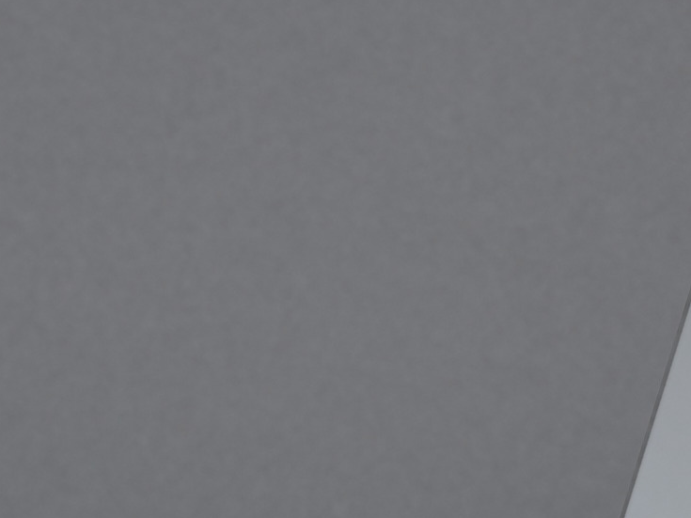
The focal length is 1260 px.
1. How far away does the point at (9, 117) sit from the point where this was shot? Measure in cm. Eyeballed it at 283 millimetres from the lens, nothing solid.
22.9
